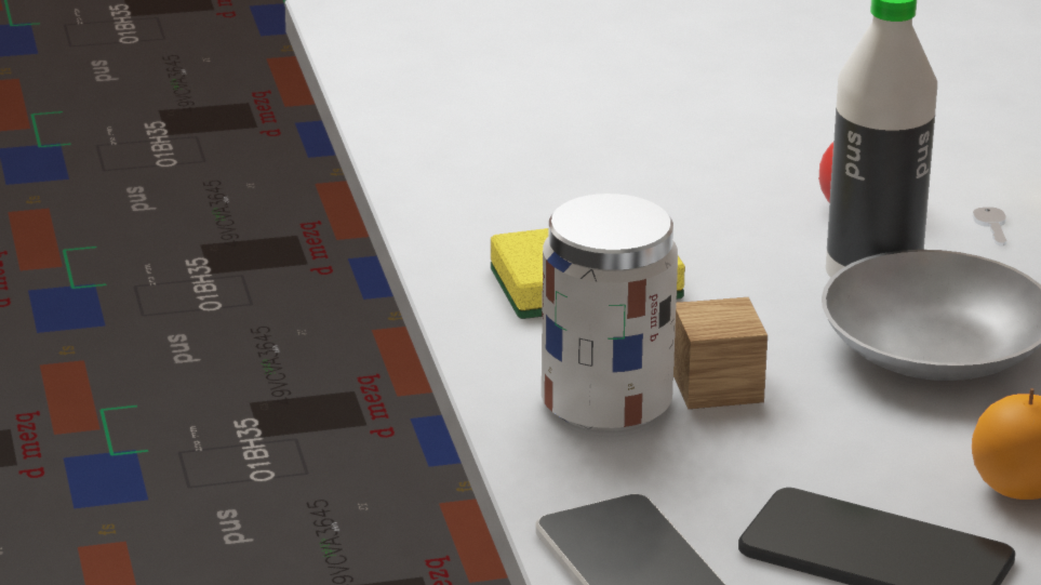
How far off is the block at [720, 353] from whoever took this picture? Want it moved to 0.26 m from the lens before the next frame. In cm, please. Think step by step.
Real size: about 5.8 cm
Edge pixels: (675, 356), (767, 349)
Apparent size = sqrt((767 - 675)^2 + (356 - 349)^2) = 92 px
Focal length: about 3130 px
Depth = focal length * real size / apparent size = 3130 * 5.8 / 92 = 197.3 cm
